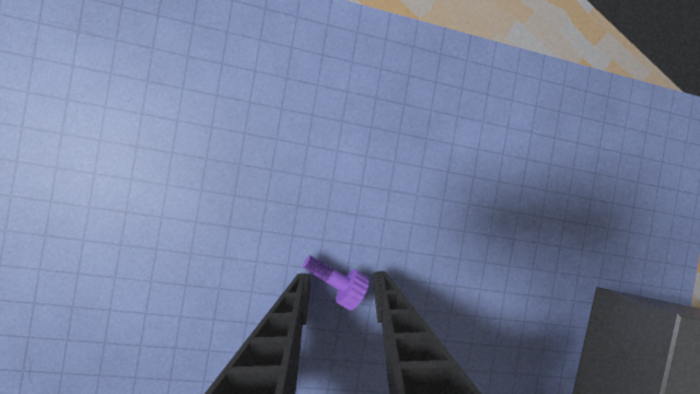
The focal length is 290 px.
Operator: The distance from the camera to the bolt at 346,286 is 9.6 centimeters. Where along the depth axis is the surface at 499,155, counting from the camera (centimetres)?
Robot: approx. 11.3 centimeters
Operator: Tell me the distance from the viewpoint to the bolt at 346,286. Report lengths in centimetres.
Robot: 9.6 centimeters
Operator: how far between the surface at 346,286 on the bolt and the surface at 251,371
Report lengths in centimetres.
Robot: approx. 3.8 centimeters
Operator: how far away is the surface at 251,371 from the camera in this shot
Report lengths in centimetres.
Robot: approx. 6.7 centimeters
